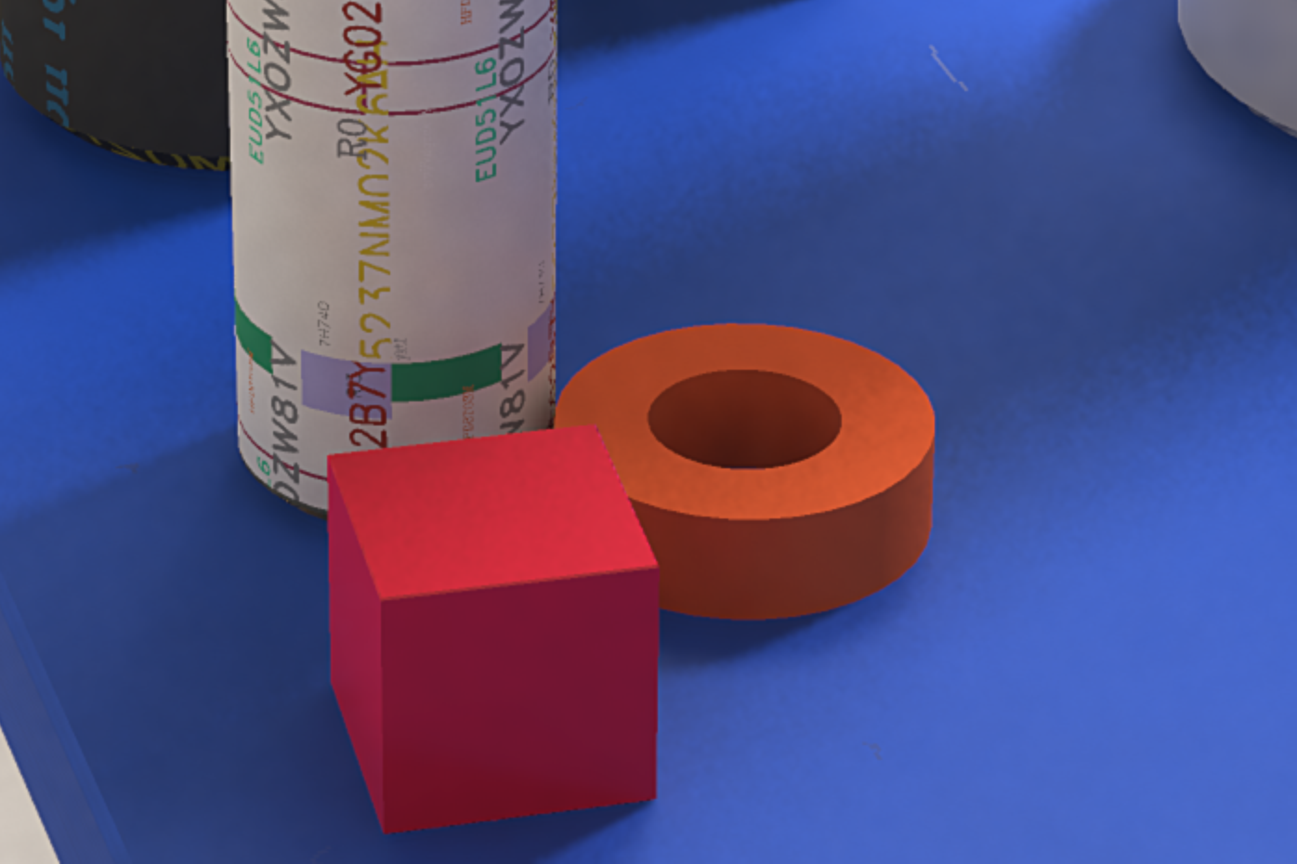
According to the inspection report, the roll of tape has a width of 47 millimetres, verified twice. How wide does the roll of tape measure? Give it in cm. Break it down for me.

Actual size ≈ 4.7 cm (given)
So the width is 4.7 cm.
